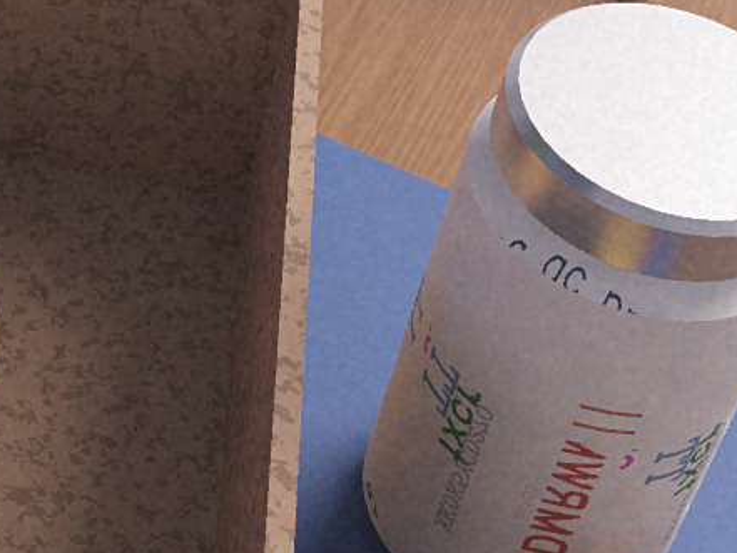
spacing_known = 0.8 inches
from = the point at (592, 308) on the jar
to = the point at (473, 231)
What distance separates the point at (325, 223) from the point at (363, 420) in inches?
about 1.7 inches

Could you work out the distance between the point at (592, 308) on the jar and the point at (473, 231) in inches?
0.8 inches

